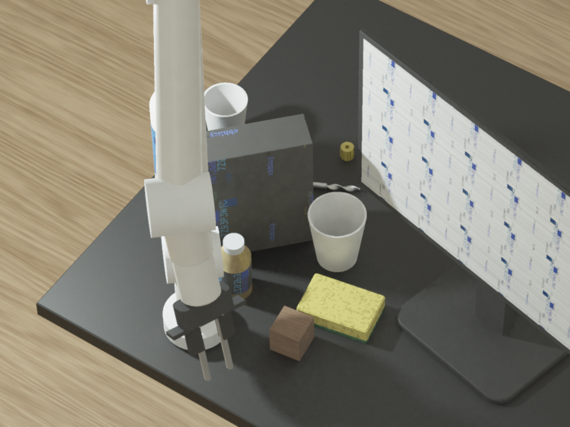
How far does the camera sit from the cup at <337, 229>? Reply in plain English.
Depth: 3.94 m.
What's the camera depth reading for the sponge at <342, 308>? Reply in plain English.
I'd say 3.85 m.
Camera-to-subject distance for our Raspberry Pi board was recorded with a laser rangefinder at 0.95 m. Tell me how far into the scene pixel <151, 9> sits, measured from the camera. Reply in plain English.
5.09 m, roughly.
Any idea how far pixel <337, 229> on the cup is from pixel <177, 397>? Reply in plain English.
Somewhere around 0.7 m.
